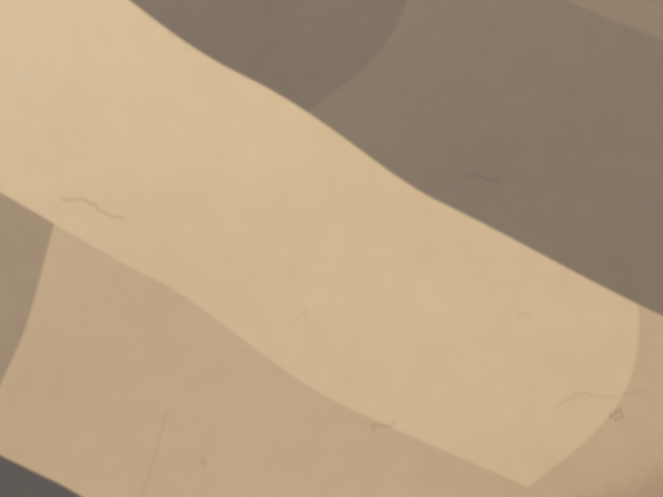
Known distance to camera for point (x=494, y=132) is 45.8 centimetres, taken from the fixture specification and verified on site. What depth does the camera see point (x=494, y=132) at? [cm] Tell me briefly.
You said it's 45.8 centimetres.

